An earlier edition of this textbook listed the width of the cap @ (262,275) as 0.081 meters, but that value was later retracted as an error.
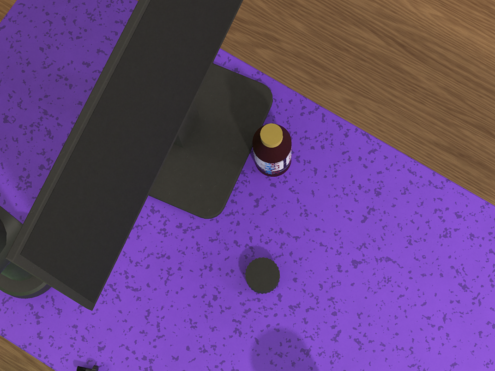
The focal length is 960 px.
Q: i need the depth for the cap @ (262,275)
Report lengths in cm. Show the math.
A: True span ≈ 4.7 cm
Endpoints: (245, 275), (279, 275)
Span in pixels = 279 - 245 = 34 px
Distance = focal length * true span / span in pixels = 960 * 4.7 / 34 = 132.7 cm
